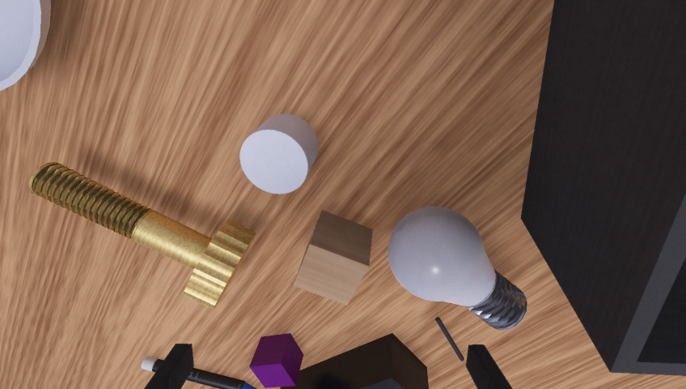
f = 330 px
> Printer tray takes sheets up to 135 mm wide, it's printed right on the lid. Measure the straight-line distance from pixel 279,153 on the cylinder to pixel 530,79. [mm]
115mm
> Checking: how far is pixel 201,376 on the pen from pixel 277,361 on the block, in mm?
101mm
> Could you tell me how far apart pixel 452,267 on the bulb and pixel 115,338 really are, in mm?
301mm
